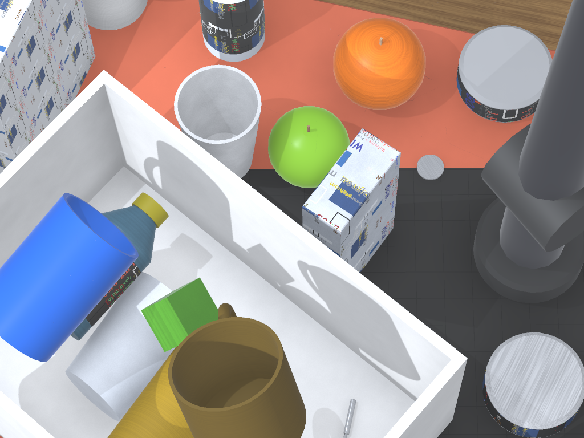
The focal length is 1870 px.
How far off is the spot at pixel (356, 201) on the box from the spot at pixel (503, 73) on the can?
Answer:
0.9 feet
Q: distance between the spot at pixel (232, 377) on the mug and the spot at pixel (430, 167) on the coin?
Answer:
Around 1 foot.
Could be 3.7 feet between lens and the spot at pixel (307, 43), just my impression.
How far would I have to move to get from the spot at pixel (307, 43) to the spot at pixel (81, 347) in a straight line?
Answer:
Approximately 1.2 feet.
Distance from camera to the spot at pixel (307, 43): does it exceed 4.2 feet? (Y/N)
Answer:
Y
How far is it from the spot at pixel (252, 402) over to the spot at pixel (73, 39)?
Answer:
Close to 1.4 feet.
